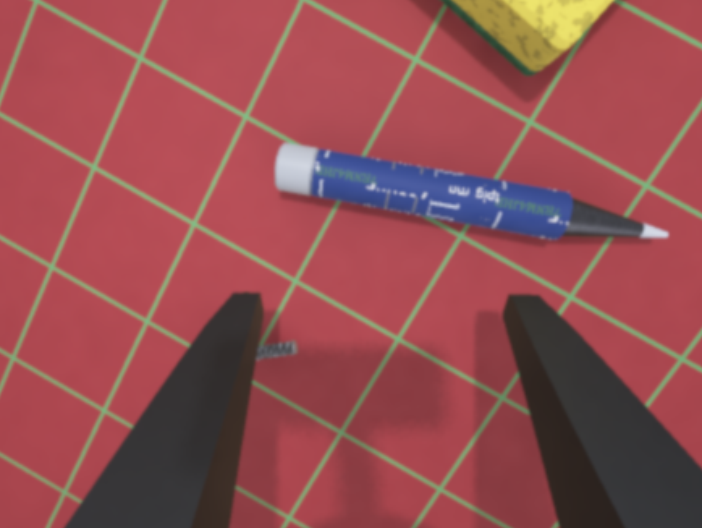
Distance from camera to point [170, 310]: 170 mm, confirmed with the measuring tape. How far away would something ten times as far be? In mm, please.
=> 1700 mm
